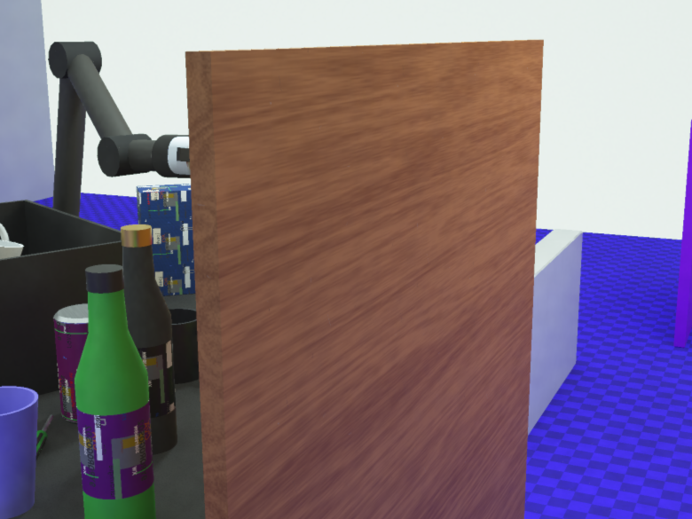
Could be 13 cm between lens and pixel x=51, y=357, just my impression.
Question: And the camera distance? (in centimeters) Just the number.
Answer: 113.8

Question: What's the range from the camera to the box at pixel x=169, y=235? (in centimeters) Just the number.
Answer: 154.3

